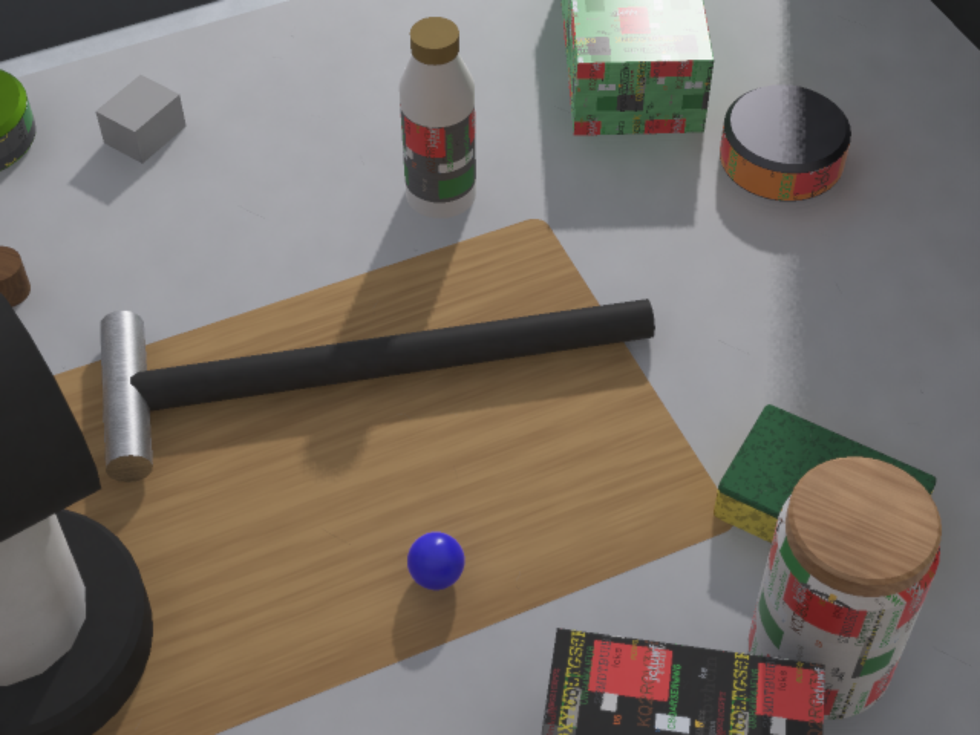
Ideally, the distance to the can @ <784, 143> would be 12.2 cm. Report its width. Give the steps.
Depth ≈ 105.0 cm
Edge pixels: (723, 130), (845, 155)
Size in the image = √((845 − 723)² + (155 − 130)²) = 125 px
Focal length ≈ 1580 px
Actual size = depth × size in the image ÷ focal length = 105.0 × 125 ÷ 1580 = 8.3 cm
